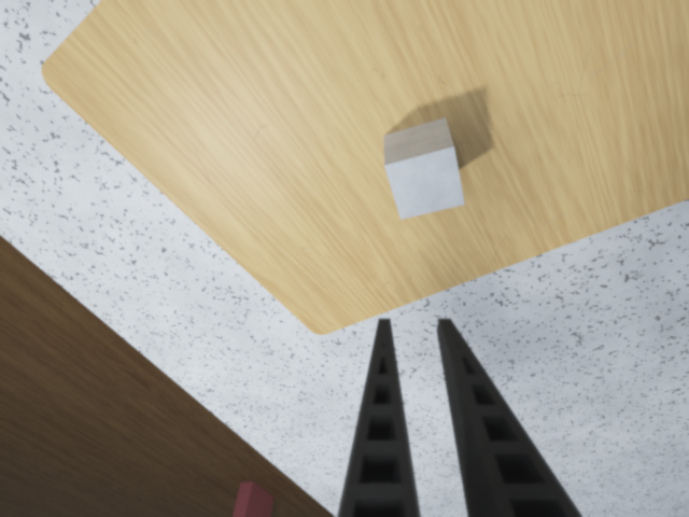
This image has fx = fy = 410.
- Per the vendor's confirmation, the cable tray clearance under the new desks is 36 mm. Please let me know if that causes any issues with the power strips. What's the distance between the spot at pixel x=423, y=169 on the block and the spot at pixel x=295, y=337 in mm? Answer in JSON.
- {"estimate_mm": 246}
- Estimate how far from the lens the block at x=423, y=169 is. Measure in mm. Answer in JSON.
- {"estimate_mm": 239}
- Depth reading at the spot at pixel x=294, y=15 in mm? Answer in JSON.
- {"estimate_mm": 226}
